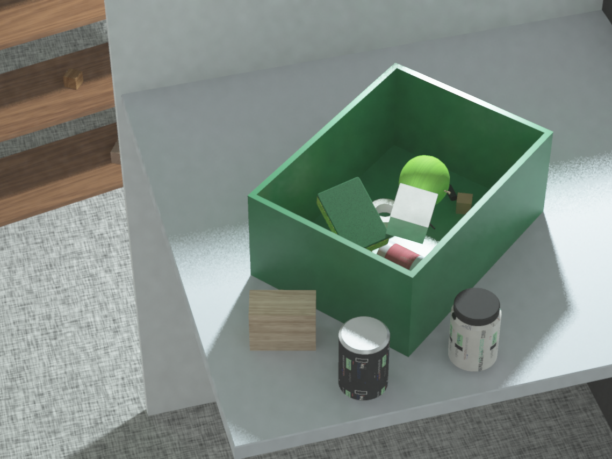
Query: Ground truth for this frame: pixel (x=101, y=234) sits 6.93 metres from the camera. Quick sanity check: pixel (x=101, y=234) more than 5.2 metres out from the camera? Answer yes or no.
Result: Yes
